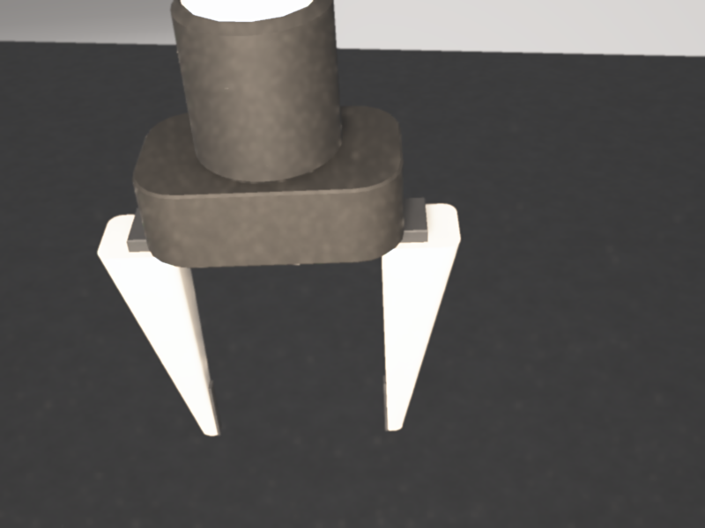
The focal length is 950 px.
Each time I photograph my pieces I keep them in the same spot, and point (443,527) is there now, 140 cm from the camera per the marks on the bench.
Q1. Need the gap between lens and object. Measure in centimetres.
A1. 140 cm

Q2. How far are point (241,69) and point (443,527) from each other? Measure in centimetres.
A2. about 125.9 cm

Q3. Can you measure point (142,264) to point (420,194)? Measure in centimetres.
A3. about 214.2 cm

